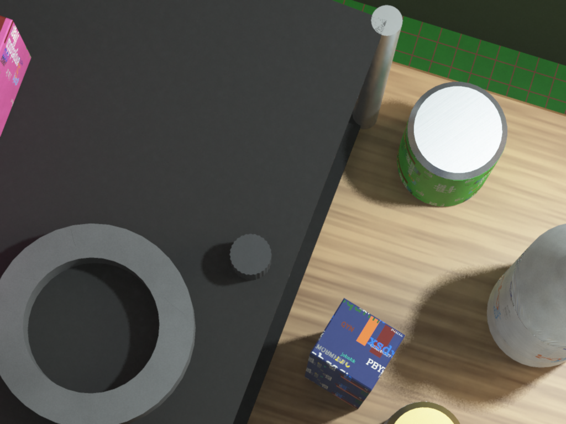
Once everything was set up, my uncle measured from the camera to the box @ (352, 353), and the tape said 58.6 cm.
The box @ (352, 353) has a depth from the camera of 58.6 cm.
